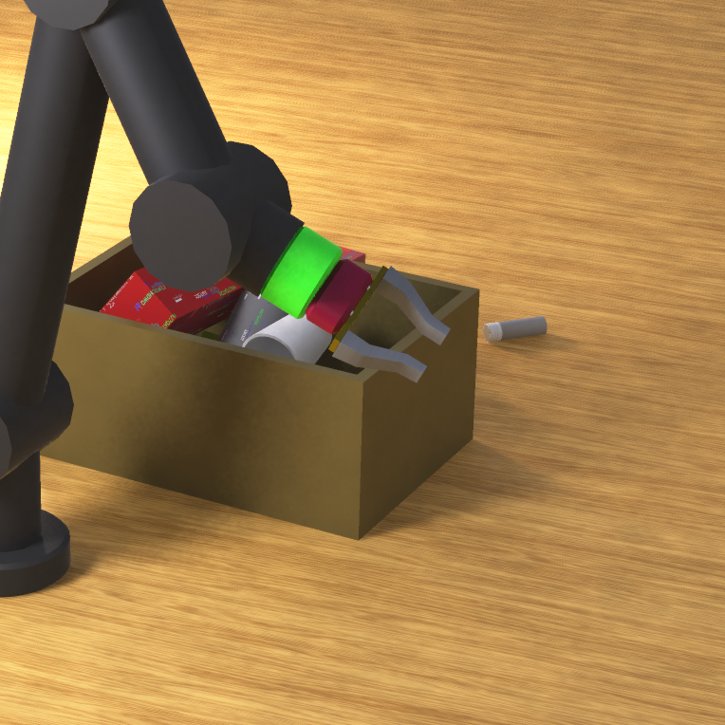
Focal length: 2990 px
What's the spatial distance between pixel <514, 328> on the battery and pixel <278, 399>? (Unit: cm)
52 cm.
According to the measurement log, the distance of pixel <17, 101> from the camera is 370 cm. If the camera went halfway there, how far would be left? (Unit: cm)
185 cm.
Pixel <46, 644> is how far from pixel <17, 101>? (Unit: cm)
134 cm.
